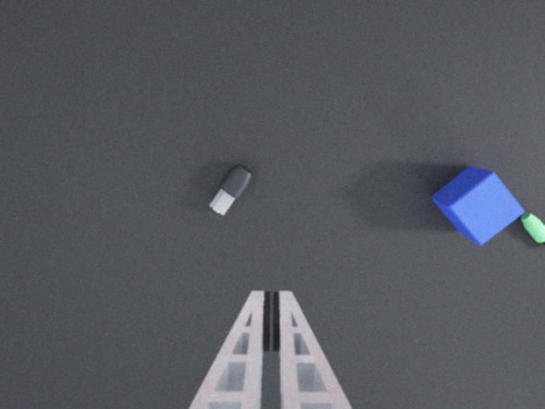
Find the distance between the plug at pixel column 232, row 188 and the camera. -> 27 cm
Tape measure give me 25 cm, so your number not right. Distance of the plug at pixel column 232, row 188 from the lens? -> 25 cm
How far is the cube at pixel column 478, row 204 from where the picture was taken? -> 23 cm
